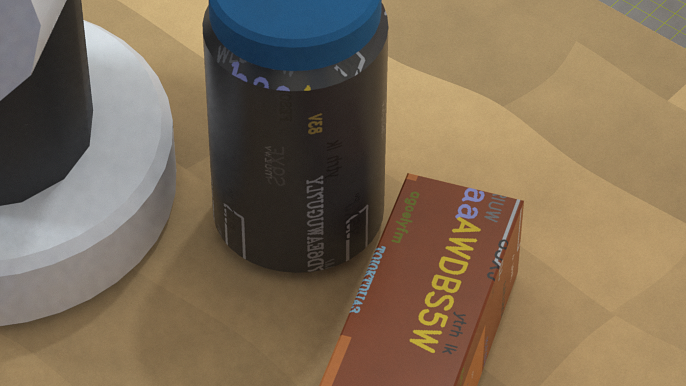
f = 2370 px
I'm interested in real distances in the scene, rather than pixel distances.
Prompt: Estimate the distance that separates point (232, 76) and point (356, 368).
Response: 4.2 in

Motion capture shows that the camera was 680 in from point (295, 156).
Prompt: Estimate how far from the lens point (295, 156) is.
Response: About 32.3 in, going by the photo. Is 680 in a typo?

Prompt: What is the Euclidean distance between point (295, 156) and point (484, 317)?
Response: 3.4 in

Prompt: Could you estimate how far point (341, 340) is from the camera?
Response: 31.5 in

